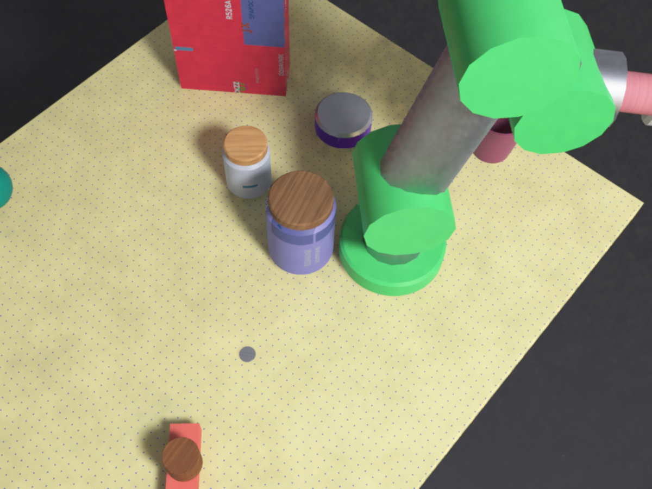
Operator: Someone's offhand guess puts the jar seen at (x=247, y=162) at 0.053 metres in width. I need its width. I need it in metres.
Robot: 0.062
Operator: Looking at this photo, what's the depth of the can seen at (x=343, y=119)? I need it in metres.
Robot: 1.166
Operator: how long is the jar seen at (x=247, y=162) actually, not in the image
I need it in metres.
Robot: 0.104
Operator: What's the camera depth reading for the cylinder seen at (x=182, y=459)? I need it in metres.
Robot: 0.89
